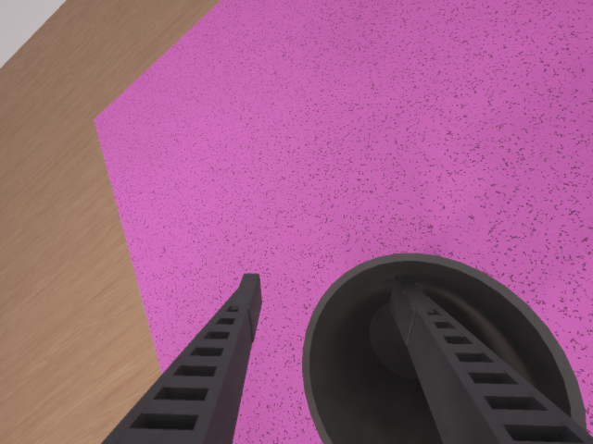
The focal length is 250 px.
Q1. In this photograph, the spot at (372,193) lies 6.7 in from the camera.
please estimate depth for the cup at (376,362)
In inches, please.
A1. 5.2 in.

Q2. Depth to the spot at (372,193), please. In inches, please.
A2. 6.7 in.

